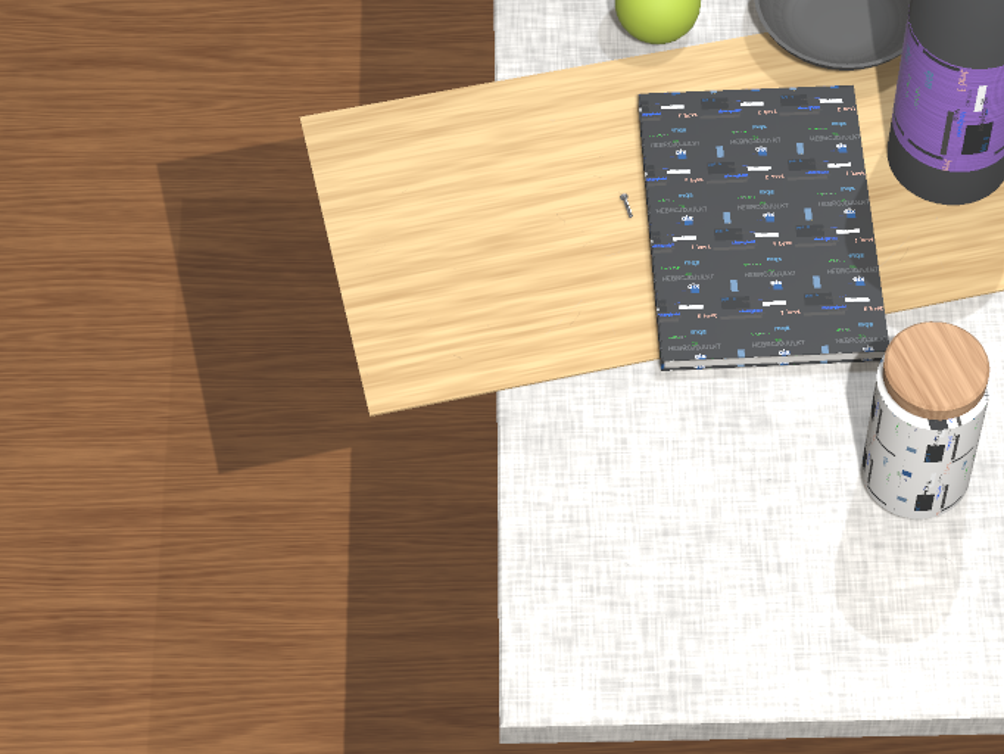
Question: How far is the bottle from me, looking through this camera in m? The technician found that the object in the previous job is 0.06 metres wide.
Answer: Approximately 1.95 metres.

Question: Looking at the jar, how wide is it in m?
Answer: 0.07 metres or so.

